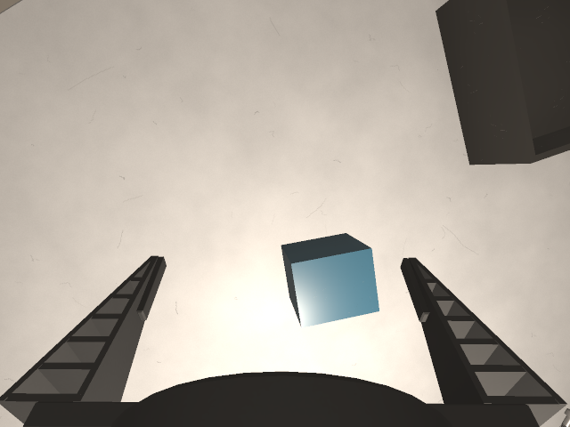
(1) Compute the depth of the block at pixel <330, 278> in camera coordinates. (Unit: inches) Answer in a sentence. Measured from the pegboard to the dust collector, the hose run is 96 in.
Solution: It's roughly 8.9 in from the lens.
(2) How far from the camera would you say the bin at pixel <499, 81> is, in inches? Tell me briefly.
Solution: Somewhere near 9.1 in.
